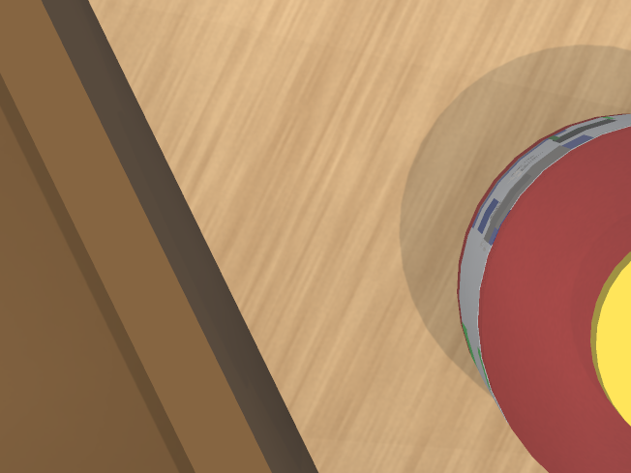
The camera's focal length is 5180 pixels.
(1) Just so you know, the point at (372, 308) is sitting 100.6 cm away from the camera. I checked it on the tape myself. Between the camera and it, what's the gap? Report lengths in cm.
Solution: 100.6 cm
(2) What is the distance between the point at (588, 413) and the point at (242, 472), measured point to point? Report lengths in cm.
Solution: Roughly 6.9 cm
